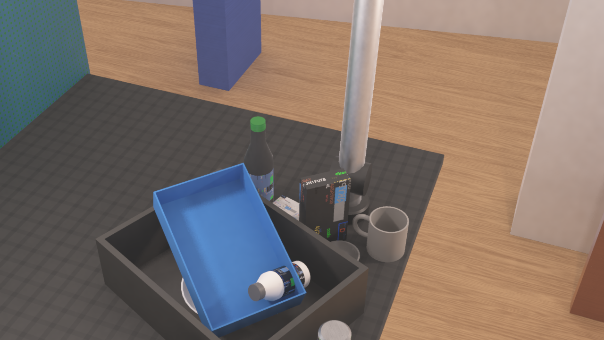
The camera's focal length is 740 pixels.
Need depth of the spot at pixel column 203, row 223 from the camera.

4.5 ft

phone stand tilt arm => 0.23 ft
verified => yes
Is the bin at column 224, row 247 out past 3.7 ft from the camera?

yep

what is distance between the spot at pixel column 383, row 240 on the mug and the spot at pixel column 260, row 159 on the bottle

1 ft

